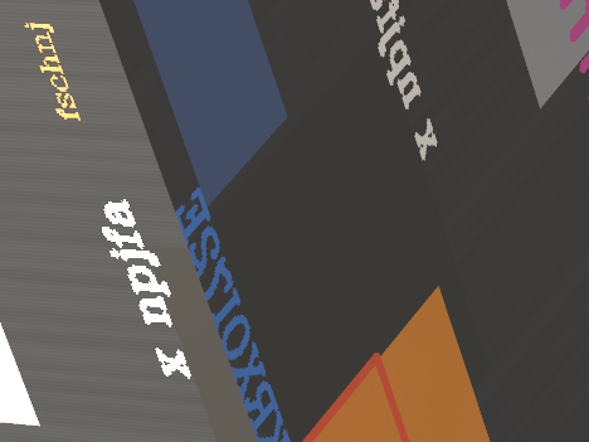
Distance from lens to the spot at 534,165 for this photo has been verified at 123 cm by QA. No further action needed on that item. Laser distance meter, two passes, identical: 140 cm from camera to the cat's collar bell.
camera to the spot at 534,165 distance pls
123 cm

